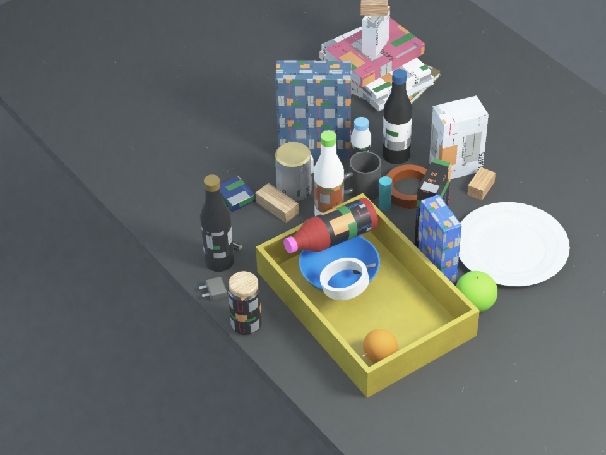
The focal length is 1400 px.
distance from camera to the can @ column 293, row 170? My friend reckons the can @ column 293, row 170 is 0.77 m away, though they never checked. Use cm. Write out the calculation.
Actual size ~ 7.2 cm
Edge pixels: (276, 172), (311, 171)
Size in pixels = sqrt((311 - 276)**2 + (172 - 171)**2) = 35 px
Distance from the camera = focal length * actual size / size in pixels = 1400 * 7.2 / 35 = 288.0 cm
